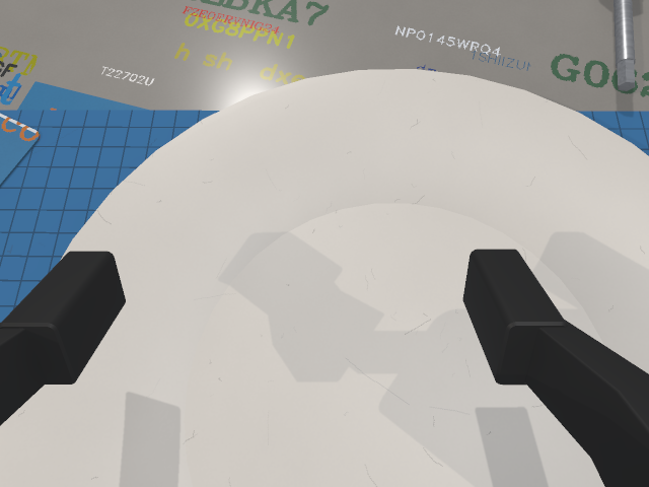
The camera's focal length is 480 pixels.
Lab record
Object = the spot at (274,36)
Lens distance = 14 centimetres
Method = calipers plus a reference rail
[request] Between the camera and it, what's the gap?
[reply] Relative to the camera, the spot at (274,36) sits at a depth of 14 centimetres.
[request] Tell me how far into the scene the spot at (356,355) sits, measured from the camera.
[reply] The spot at (356,355) sits 10.3 centimetres from the camera.
